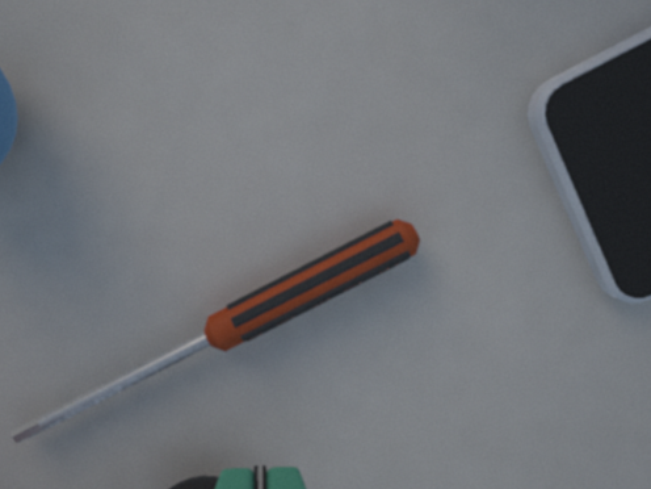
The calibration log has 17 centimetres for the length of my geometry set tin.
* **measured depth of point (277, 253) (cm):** 18
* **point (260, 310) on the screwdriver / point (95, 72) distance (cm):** 9
